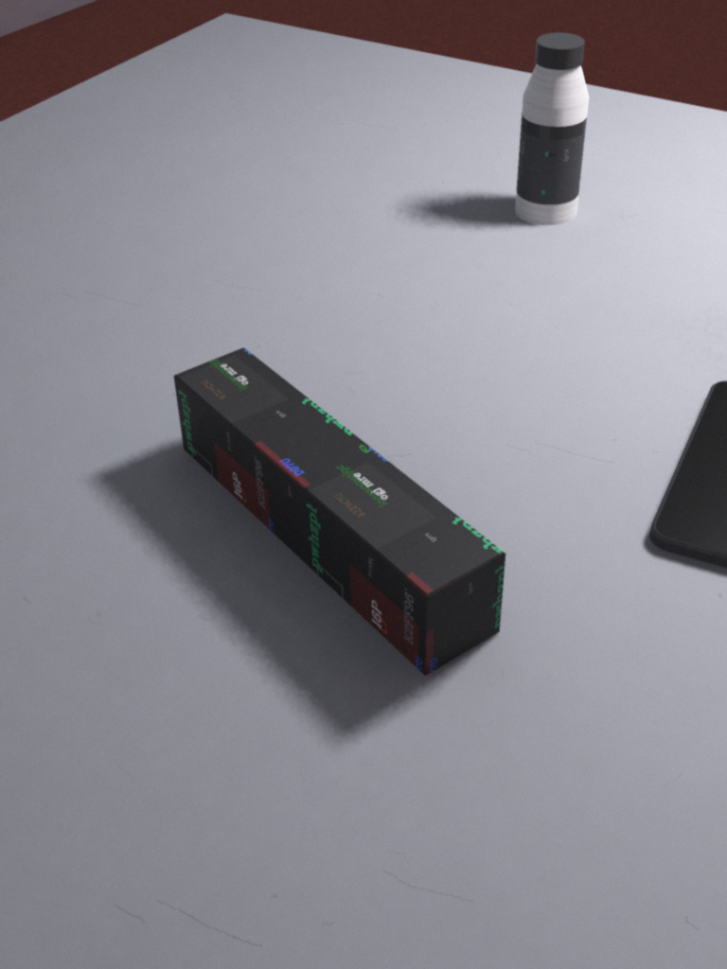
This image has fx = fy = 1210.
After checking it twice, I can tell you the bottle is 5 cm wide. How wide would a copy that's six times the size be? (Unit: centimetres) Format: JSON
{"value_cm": 30}
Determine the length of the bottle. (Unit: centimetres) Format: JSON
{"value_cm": 14.4}
